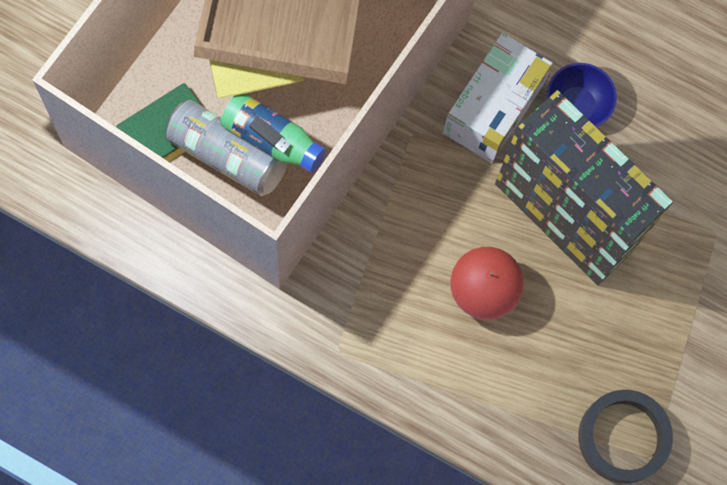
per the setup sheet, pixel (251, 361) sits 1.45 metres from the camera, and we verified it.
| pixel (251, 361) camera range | 1.45 metres |
